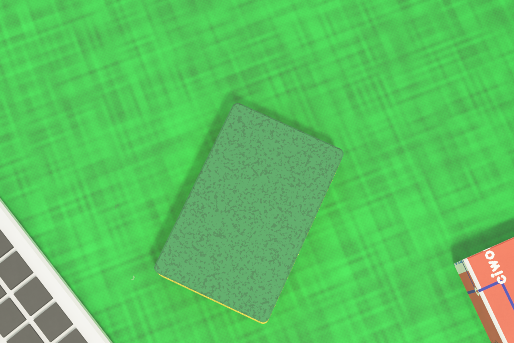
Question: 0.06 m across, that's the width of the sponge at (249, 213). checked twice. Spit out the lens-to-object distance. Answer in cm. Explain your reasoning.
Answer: Real span = 6.0 cm, as given
Endpoints: (193, 186), (305, 238)
Apparent span = sqrt((305 - 193)**2 + (238 - 186)**2) = 123 px
Focal length ~ 890 px
Distance = focal length * real span / apparent span = 890 * 6.0 / 123 = 43.4 cm
